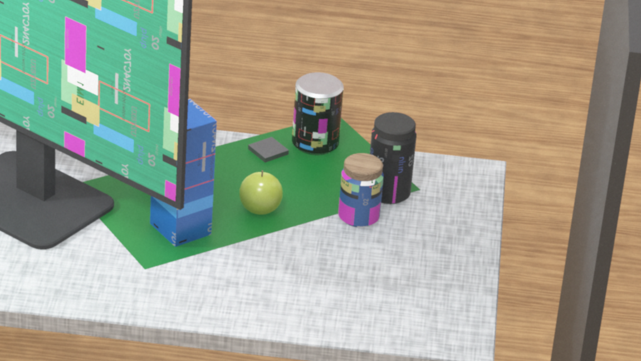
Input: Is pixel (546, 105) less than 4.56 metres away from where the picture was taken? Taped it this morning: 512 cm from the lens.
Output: no
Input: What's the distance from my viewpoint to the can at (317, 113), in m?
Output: 3.33 metres.
